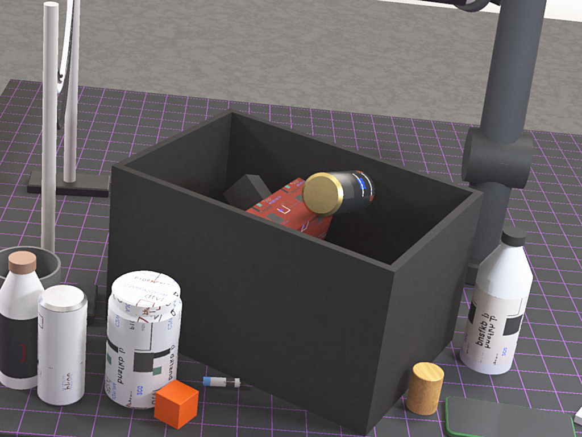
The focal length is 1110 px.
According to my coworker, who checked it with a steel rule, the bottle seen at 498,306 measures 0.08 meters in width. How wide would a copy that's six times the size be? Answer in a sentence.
That would be 0.48 meters.
